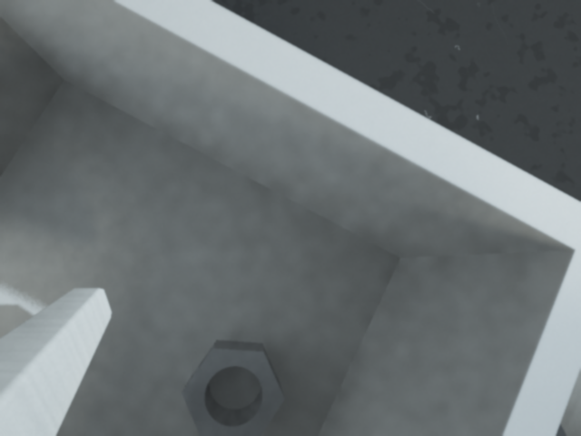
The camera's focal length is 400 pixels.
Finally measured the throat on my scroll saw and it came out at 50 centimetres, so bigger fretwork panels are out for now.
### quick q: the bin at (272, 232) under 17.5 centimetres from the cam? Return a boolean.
true

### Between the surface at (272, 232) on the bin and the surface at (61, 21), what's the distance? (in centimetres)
8.1 centimetres

